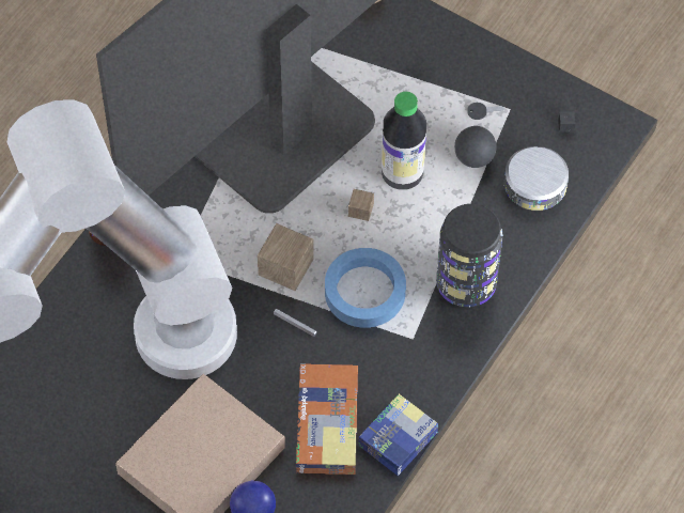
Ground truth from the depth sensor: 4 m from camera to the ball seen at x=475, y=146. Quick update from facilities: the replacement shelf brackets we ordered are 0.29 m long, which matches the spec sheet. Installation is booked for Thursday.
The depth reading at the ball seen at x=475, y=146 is 4 m.
